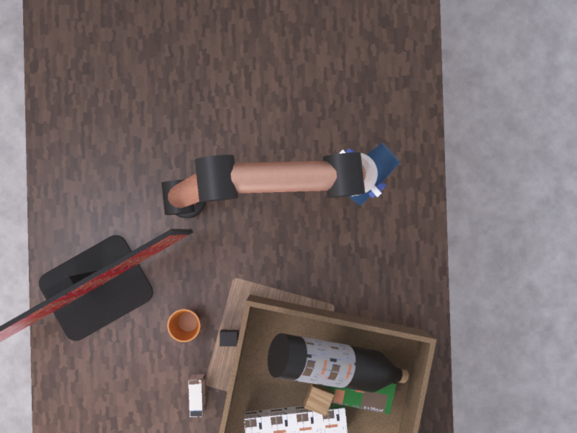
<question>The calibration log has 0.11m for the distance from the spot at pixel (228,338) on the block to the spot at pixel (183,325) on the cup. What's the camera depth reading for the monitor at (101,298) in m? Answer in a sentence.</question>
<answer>The z-distance from the camera to the monitor at (101,298) is 1.87m.</answer>
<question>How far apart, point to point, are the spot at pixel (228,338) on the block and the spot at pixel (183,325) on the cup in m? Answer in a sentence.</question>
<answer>The vector from the spot at pixel (228,338) on the block to the spot at pixel (183,325) on the cup has a length of 0.11m.</answer>
